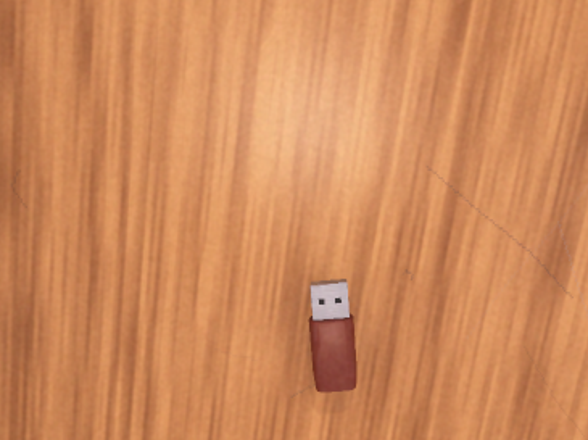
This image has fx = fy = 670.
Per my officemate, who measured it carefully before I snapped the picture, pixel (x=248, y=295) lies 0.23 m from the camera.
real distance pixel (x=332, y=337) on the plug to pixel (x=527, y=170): 0.085 m
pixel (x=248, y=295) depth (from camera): 0.23 m
